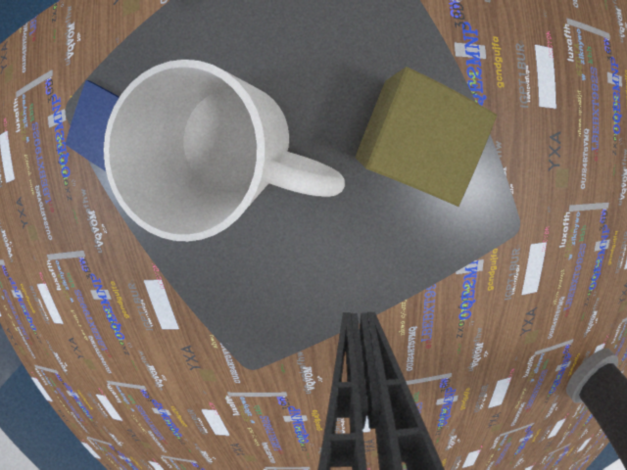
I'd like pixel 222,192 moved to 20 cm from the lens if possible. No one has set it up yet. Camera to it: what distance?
About 20.3 cm.
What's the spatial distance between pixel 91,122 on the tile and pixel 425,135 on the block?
About 23.6 cm.
